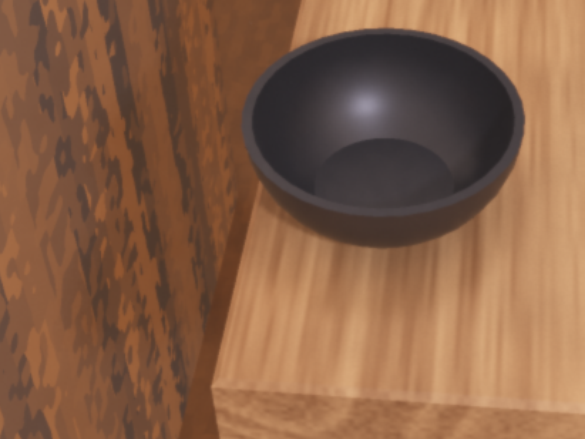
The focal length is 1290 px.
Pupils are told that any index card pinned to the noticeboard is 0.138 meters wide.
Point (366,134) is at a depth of 0.406 meters.
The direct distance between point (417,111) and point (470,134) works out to 0.02 meters.
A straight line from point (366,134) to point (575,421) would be 0.117 meters long.
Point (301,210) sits 0.353 meters from the camera.
